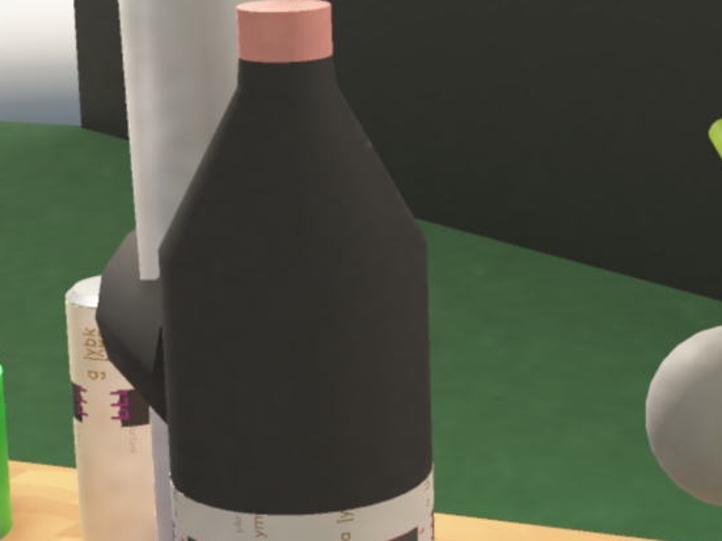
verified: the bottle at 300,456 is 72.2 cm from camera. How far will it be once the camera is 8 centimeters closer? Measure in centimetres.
64.2
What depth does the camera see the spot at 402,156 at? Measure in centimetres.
514.6
